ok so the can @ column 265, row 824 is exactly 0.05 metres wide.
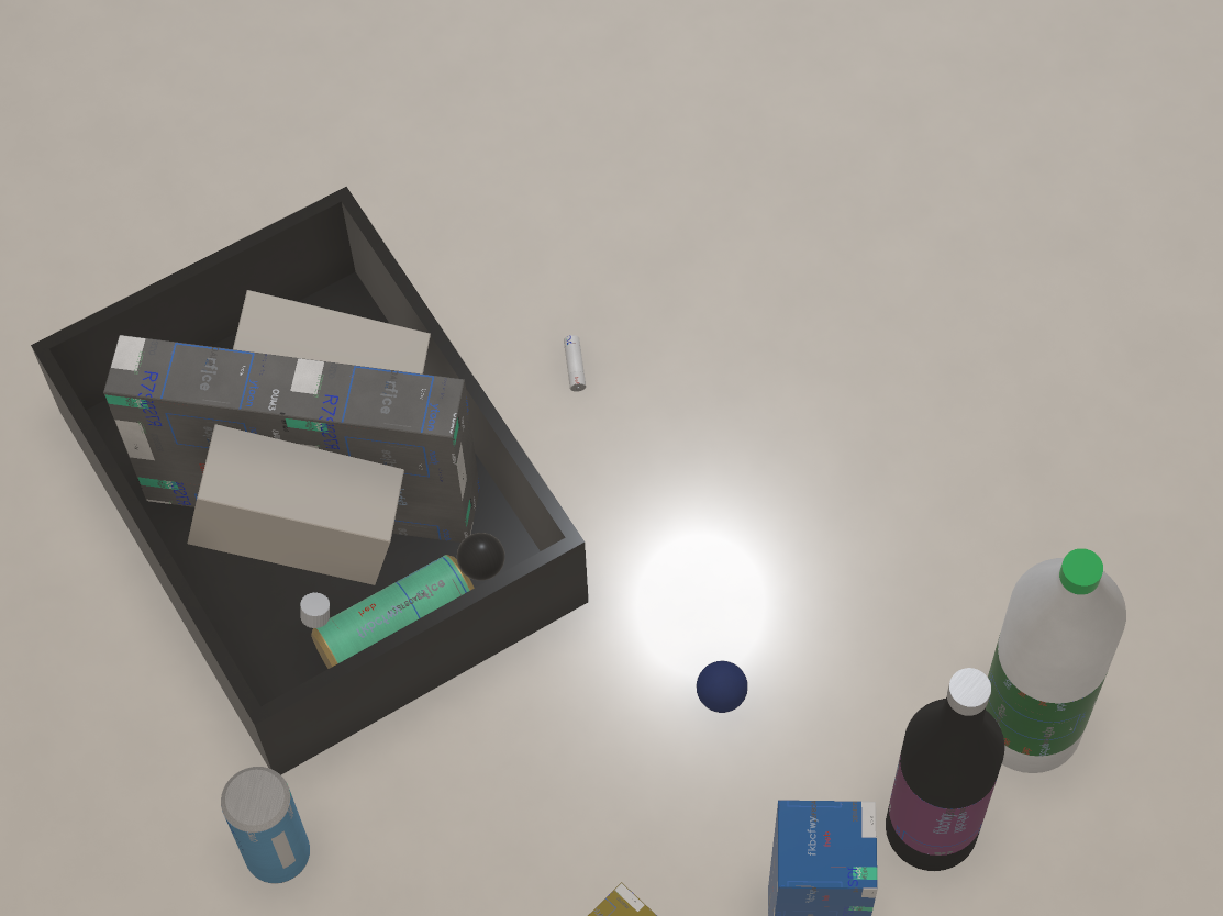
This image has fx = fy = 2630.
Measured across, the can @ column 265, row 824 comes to 0.05 metres.
